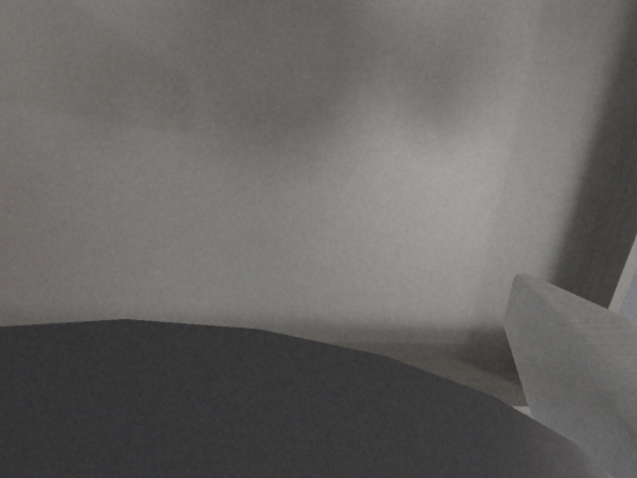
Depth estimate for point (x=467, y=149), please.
around 0.13 m
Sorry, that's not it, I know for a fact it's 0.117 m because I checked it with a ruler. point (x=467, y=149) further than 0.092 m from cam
yes
